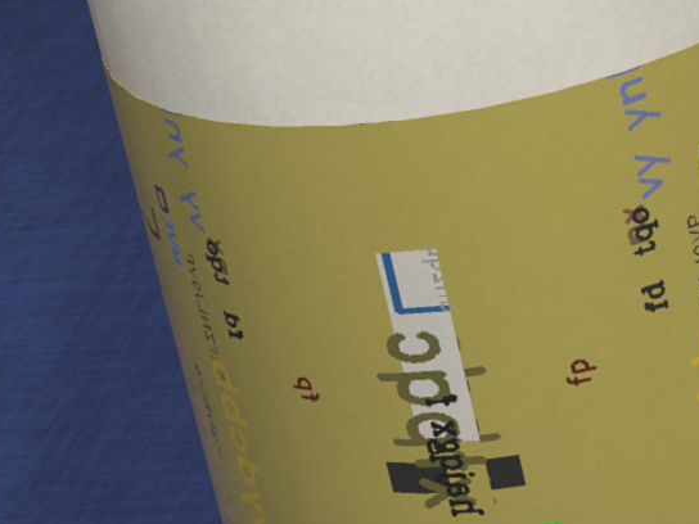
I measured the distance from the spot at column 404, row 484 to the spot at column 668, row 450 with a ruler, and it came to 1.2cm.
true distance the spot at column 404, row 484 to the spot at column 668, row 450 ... 1.2cm
